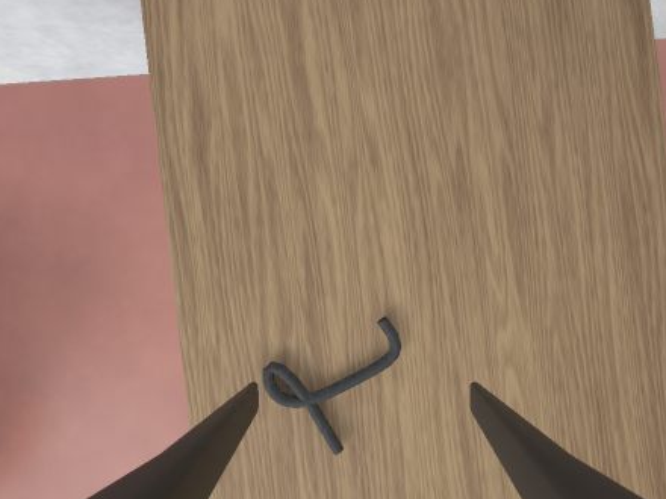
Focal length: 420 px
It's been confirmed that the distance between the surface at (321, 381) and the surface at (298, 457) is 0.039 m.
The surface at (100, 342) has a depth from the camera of 0.216 m.
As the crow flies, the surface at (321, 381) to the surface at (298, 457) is 0.039 m.
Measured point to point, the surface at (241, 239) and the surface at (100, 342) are 0.086 m apart.
